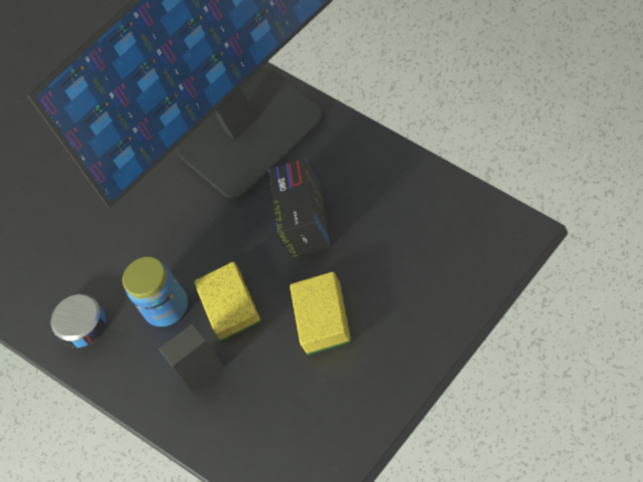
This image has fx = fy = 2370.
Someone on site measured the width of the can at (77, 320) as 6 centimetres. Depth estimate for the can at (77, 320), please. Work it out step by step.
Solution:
True size = 6.0 cm (as stated)
Opposite edges: (59, 338), (96, 302)
Size in pixels = √((96 - 59)² + (338 - 302)²) = 52 px
Depth = focal length · true size / size in pixels = 2370 · 6.0 / 52 = 273.5 cm
